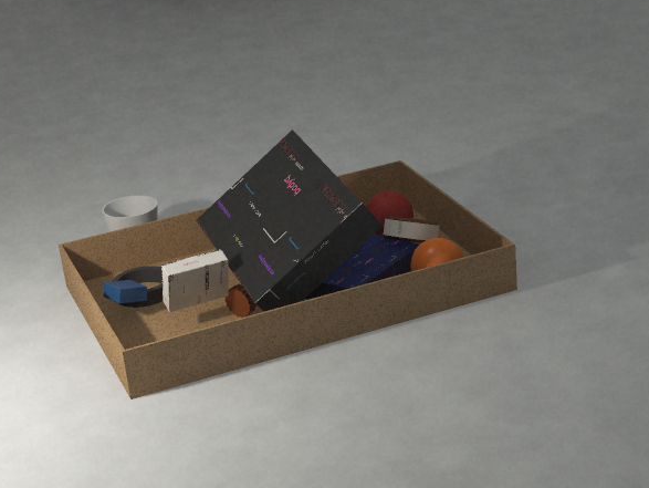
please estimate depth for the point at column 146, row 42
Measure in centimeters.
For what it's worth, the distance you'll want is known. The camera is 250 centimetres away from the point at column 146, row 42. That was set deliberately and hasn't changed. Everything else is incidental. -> 250 centimetres
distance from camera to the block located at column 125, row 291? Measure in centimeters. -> around 151 centimetres
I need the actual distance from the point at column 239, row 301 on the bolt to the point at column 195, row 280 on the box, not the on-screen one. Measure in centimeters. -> around 6 centimetres
